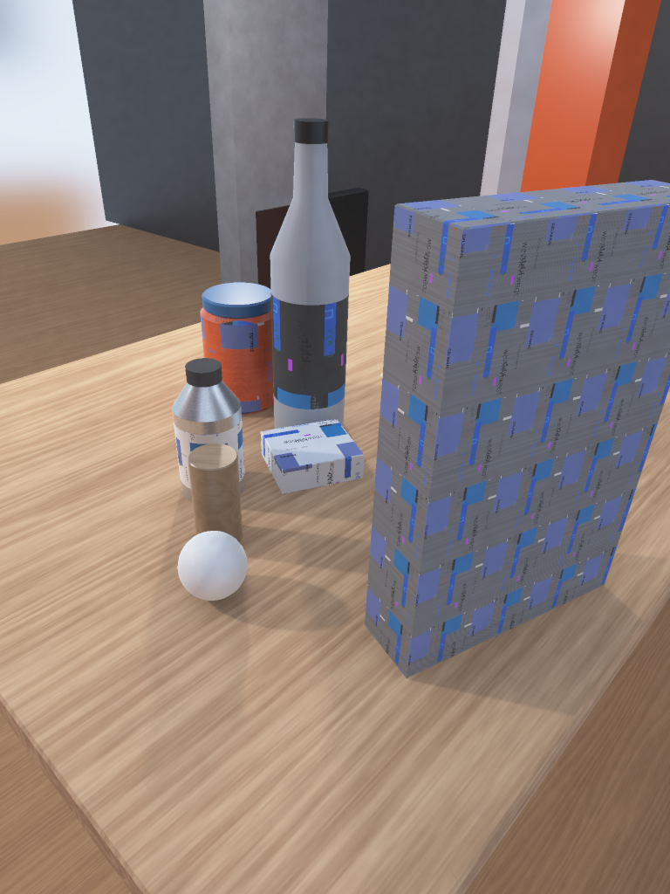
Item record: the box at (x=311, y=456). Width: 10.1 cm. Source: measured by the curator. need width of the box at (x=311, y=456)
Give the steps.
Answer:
Real size ≈ 10.1 cm (as stated)
No estimate is needed, so the answer is 10.1 cm.
